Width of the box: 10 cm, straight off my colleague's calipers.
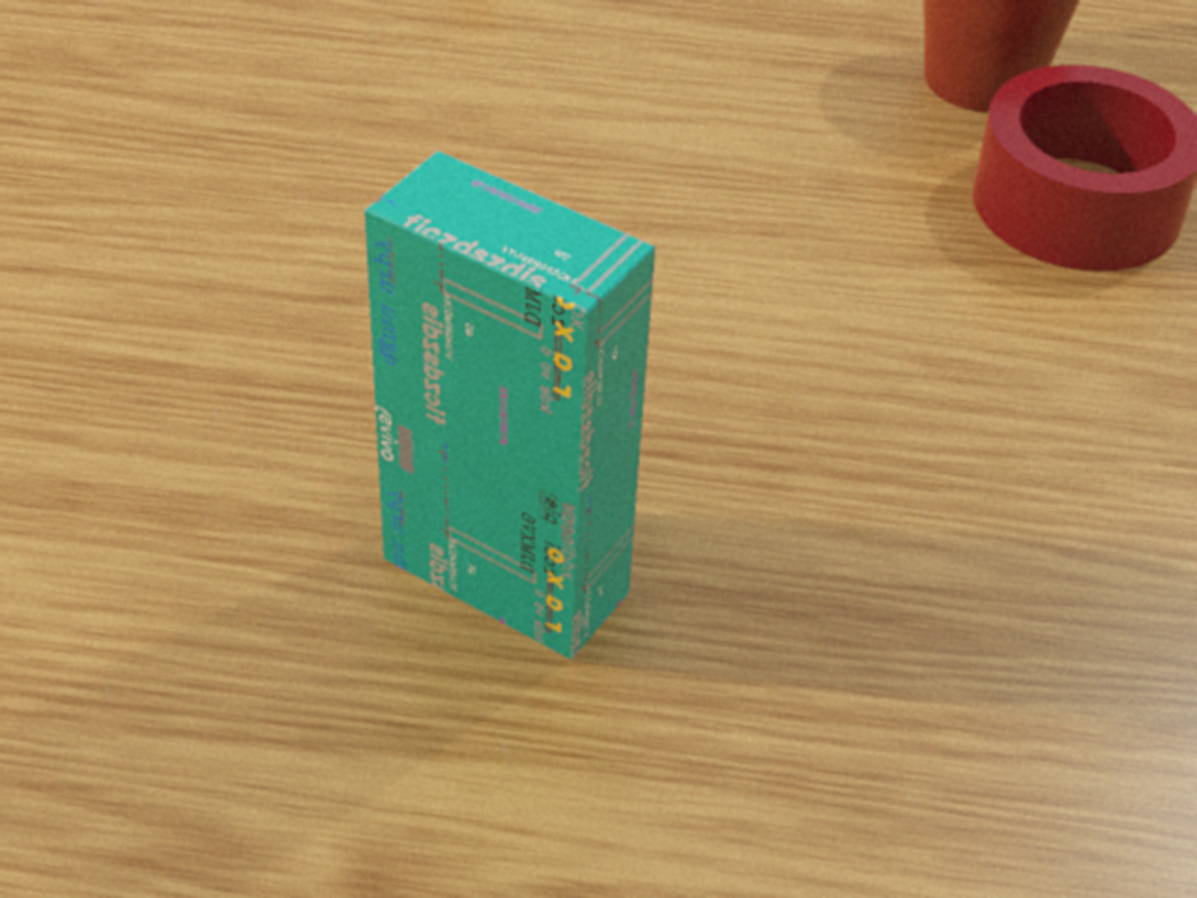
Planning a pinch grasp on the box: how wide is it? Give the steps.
Real span: about 10.0 cm (your figure)
No estimate is needed, so the answer is 10.0 cm.
